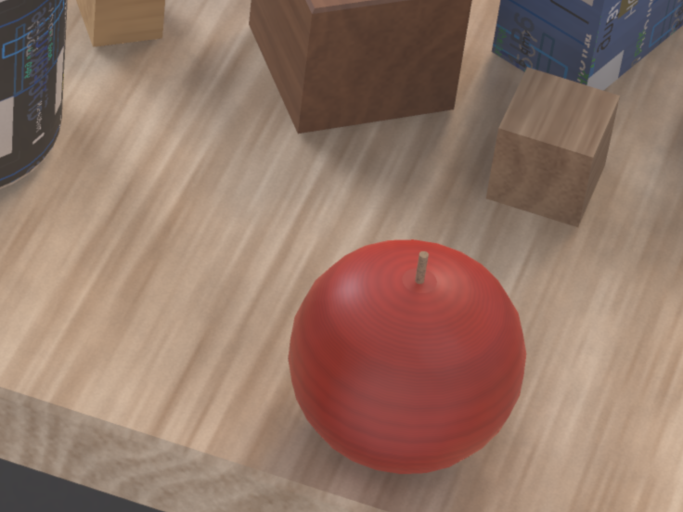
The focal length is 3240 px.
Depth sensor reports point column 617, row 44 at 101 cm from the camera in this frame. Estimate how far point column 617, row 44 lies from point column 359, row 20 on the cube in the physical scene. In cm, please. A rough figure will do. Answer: Approx. 9 cm
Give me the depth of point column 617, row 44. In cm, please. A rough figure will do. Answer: 101 cm
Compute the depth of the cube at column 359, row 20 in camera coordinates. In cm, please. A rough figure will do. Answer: Approx. 97 cm
